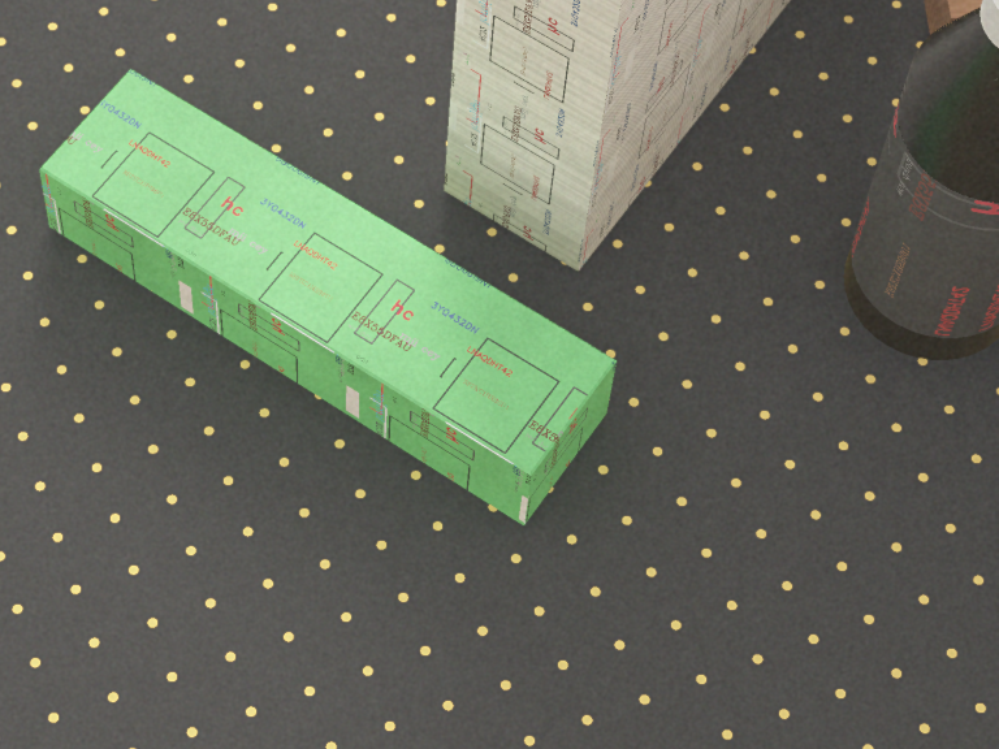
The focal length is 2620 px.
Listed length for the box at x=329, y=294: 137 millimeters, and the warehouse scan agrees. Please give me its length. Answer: 137 millimeters.
